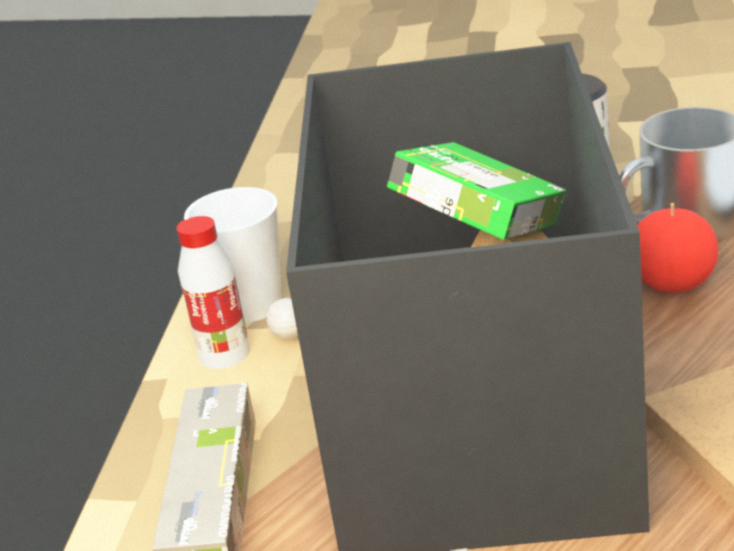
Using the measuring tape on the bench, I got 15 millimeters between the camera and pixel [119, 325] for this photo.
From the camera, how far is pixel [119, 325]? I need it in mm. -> That 15 millimeters doesn't fit this picture. I'd estimate 2461 millimeters.
